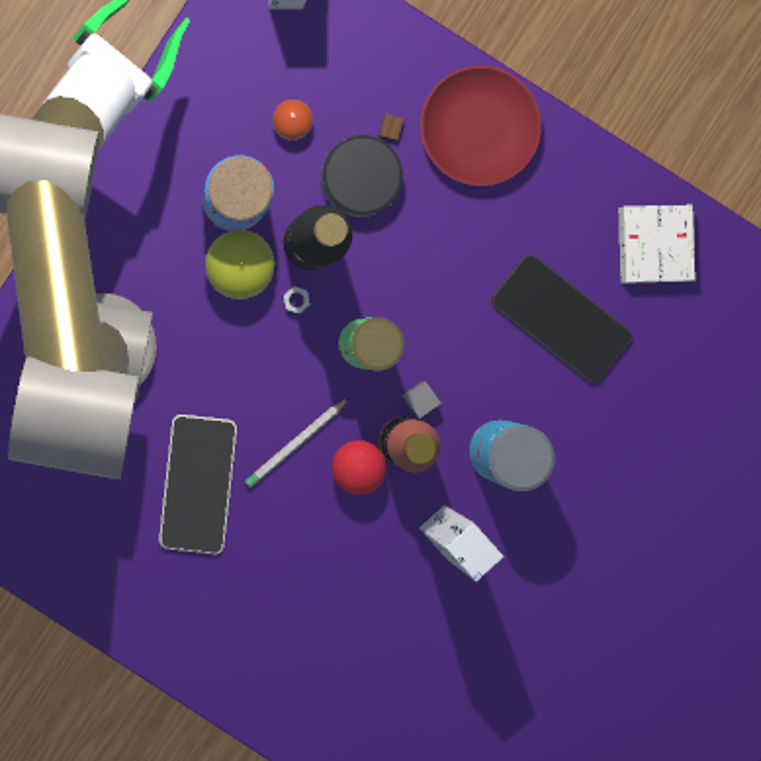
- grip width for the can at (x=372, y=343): 0.05 m.
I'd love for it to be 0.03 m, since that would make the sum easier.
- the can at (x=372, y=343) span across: 0.05 m.
